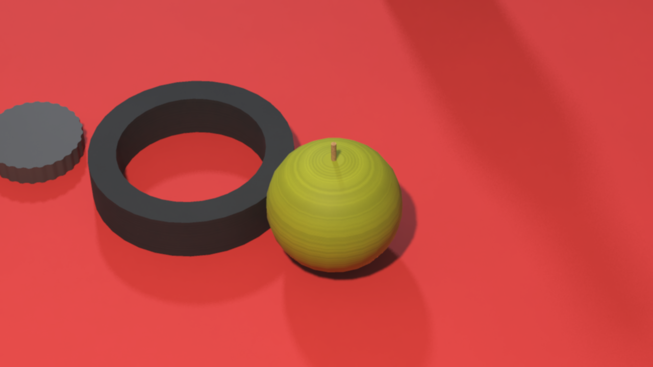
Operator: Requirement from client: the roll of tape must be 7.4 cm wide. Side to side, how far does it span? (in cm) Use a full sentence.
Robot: The physical width of the roll of tape comes out to 9.4 cm.
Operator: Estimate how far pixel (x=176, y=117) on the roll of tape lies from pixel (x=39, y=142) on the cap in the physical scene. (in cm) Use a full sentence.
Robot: The distance from pixel (x=39, y=142) on the cap to pixel (x=176, y=117) on the roll of tape is 7.3 cm.
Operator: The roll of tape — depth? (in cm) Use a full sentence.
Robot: The z-distance from the camera to the roll of tape is 89.1 cm.
